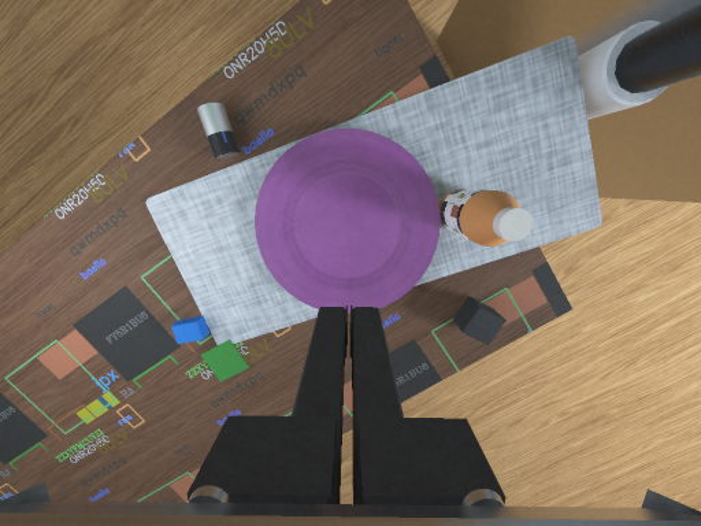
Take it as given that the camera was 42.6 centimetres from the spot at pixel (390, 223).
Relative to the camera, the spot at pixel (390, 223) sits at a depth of 42.6 centimetres.
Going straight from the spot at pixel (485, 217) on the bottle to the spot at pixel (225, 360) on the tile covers 44 centimetres.
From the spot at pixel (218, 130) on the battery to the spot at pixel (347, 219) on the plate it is 19.8 centimetres.
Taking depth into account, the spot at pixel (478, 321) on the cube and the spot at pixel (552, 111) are 29.2 centimetres apart.
